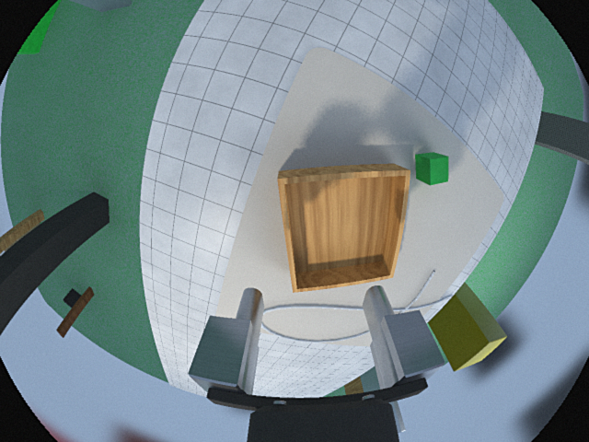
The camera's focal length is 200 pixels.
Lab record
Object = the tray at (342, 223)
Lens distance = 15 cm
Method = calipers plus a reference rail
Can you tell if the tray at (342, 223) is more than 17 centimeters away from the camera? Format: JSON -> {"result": false}
